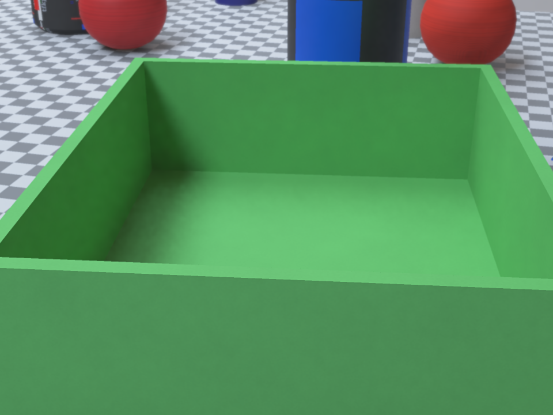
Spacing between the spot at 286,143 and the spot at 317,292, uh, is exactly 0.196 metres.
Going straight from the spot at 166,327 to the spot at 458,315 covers 0.077 metres.
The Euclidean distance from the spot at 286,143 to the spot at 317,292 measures 0.196 metres.
